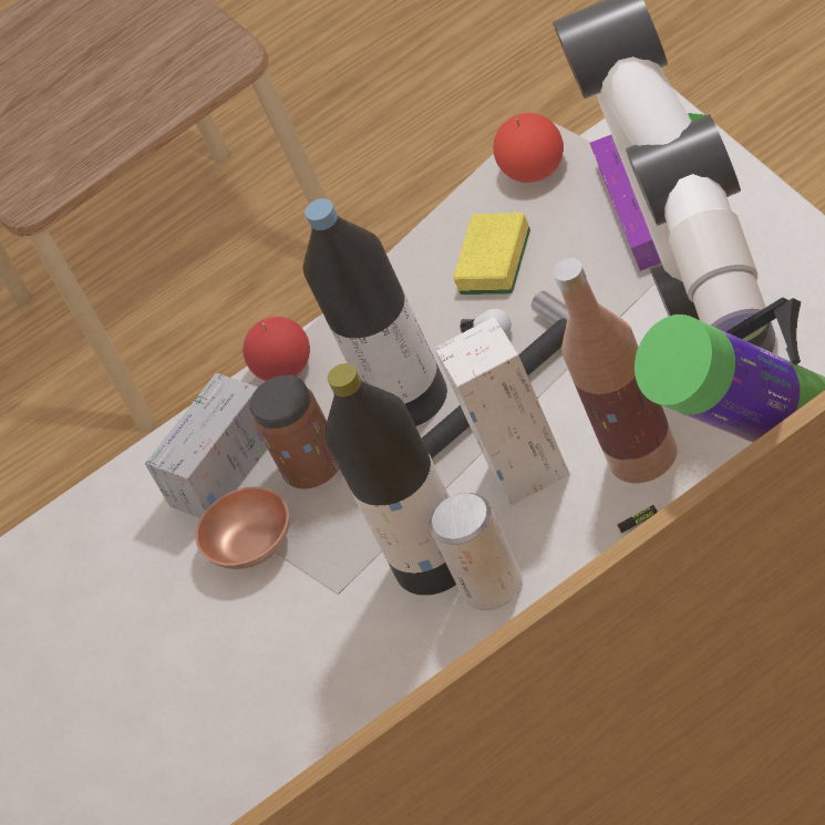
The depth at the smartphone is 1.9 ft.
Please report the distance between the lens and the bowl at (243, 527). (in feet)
around 12.3 ft

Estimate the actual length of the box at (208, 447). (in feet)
around 0.5 ft

